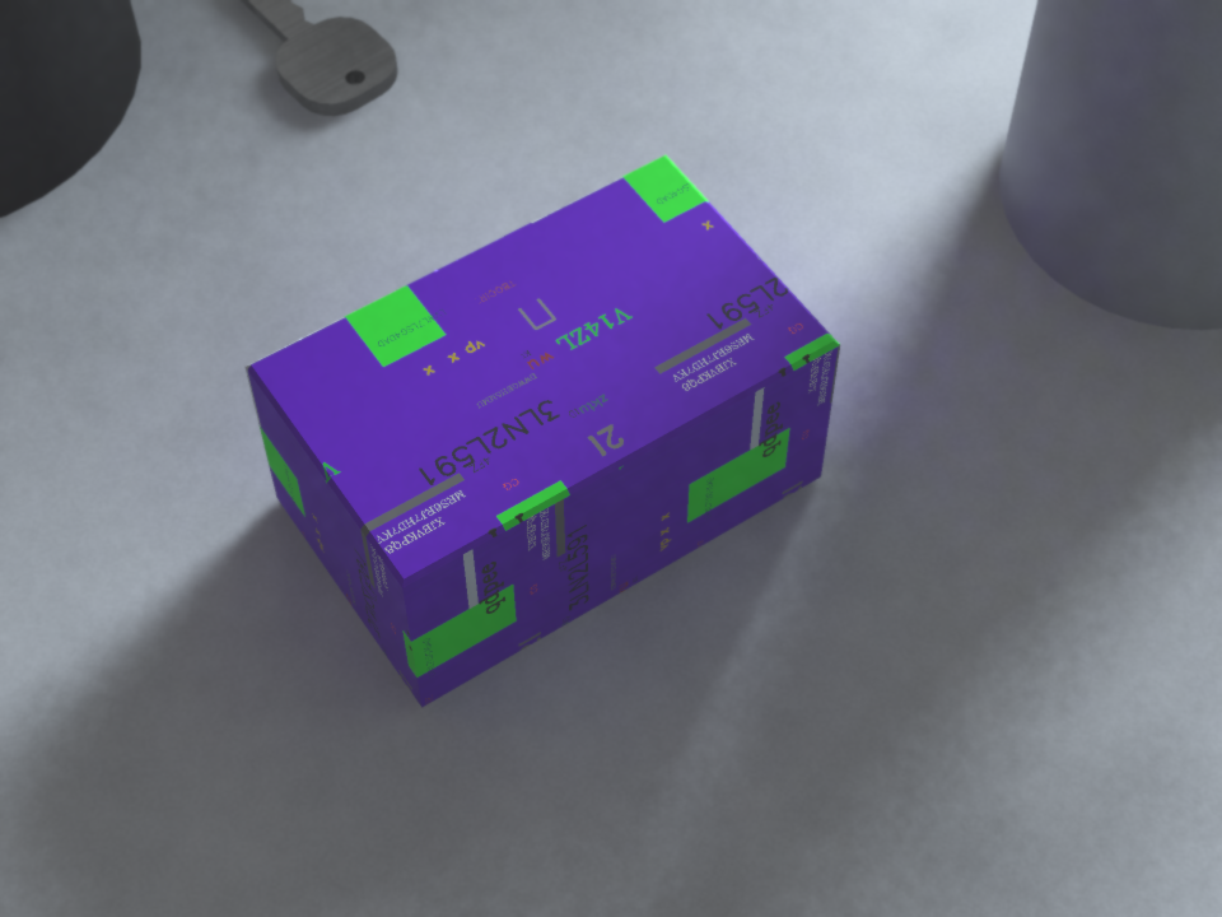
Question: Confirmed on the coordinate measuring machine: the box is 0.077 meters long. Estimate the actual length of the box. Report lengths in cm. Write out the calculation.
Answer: Actual size = 7.7 cm (given)
No estimate is needed, so the answer is 7.7 cm.
